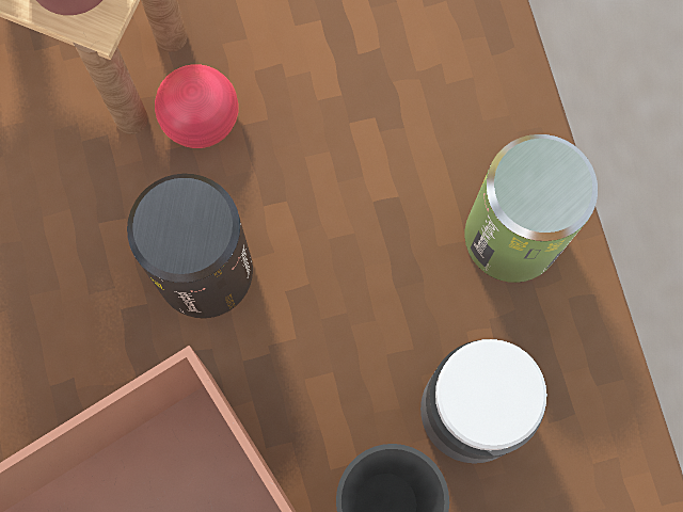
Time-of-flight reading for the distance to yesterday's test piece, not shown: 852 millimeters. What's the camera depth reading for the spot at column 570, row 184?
677 millimeters
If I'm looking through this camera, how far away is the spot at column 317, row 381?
771 millimeters
